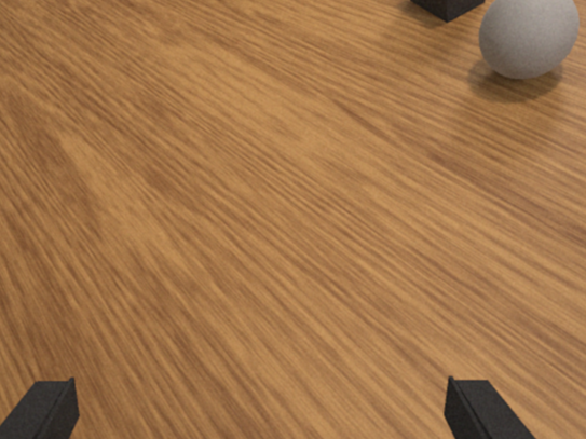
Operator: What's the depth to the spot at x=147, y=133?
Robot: 33.9 centimeters.
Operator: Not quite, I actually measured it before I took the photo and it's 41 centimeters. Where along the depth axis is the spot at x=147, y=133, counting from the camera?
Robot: 41 centimeters.
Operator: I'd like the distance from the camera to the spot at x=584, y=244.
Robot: 26.8 centimeters.
